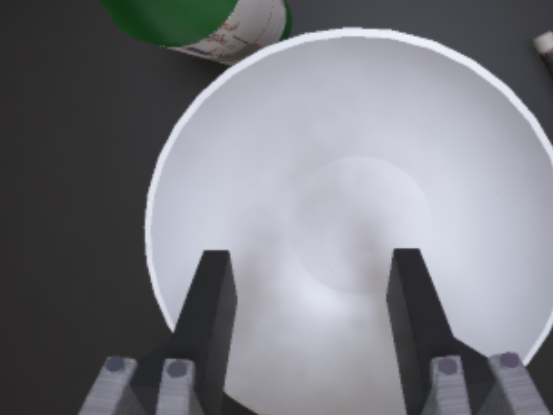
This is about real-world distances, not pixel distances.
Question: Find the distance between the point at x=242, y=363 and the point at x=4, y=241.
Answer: approx. 21.7cm

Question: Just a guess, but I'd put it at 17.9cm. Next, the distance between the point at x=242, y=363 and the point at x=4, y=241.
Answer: approx. 21.7cm

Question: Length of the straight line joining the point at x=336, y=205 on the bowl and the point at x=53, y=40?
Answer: approx. 20.8cm

